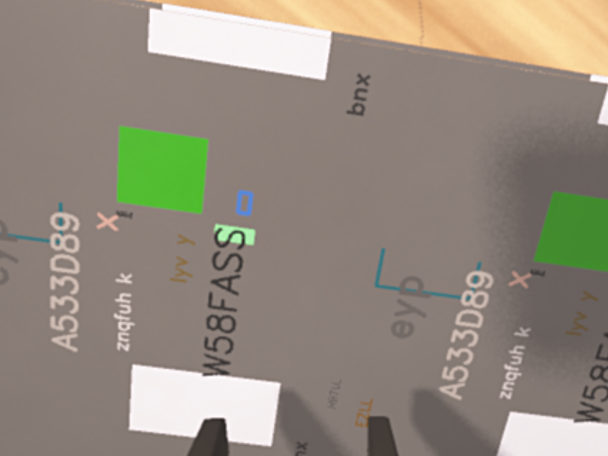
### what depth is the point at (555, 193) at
15.1 centimeters

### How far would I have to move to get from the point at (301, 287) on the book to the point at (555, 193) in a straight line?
5.9 centimeters

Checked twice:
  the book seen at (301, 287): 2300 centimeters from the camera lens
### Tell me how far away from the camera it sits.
I think there's been a mix-up: it looks like 16.1 centimeters, not 2300 centimeters.

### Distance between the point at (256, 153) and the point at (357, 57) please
2.9 centimeters

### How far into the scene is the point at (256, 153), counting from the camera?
15 centimeters

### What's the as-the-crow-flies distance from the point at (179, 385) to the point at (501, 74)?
10.2 centimeters

